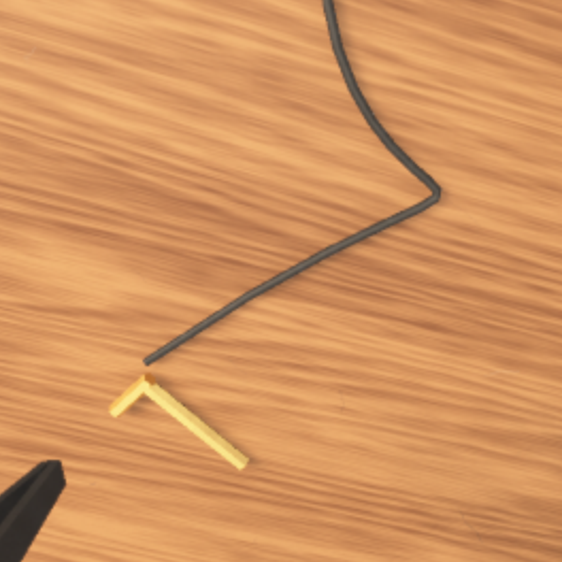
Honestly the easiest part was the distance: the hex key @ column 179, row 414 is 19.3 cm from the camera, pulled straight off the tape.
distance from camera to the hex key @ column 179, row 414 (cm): 19.3
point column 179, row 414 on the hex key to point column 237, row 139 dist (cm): 10
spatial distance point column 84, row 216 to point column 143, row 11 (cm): 6.5
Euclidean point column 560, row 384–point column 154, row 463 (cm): 15.6
